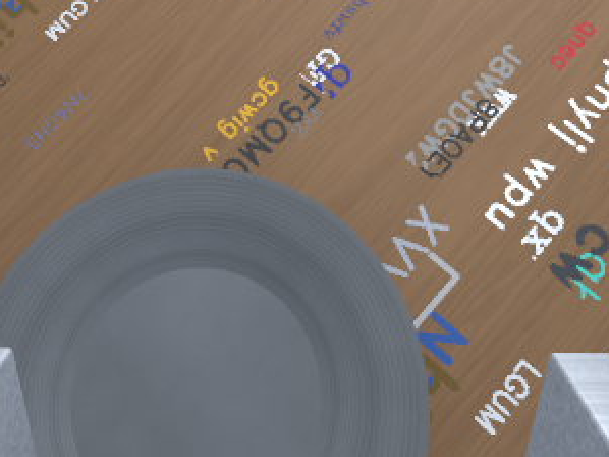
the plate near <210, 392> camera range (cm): 21.1
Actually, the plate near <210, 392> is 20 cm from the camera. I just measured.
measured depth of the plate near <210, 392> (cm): 20
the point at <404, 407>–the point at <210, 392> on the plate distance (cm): 6.5
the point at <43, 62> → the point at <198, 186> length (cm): 9.6
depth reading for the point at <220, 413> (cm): 19.8
